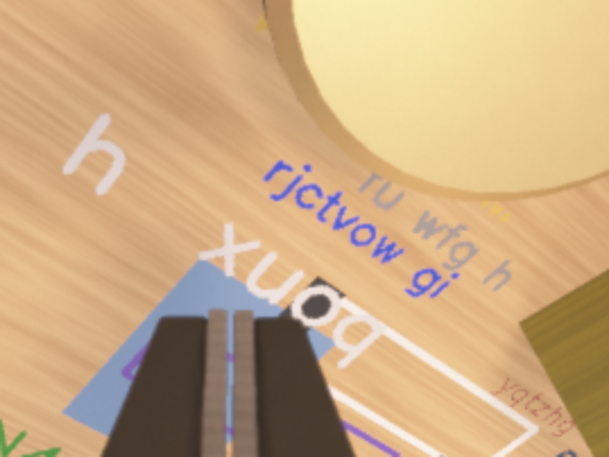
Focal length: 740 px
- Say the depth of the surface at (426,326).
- About 19.3 cm.
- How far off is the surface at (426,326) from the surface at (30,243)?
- About 10.1 cm.
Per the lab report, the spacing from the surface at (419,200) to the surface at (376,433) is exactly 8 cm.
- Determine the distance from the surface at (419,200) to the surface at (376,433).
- 8 cm.
